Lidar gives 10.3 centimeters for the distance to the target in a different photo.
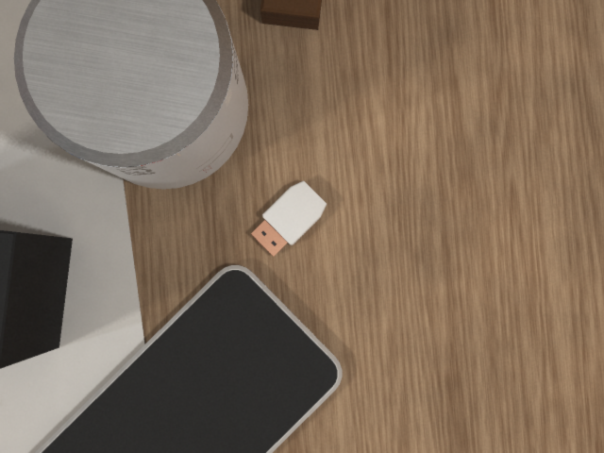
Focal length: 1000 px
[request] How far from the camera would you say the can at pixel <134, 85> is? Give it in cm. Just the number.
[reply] 33.2
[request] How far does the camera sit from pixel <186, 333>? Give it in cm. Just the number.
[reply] 43.1
